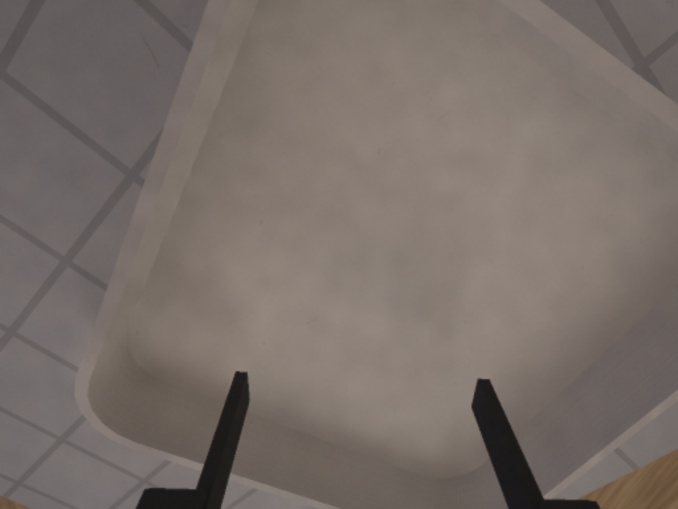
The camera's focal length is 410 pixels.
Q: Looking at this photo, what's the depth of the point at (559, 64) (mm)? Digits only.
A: 97
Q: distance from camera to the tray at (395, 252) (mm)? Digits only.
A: 135
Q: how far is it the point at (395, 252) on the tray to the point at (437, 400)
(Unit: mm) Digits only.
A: 71
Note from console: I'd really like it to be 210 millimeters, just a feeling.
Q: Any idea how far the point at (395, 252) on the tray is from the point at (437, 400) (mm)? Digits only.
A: 71
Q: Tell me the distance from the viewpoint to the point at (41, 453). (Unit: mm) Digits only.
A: 183
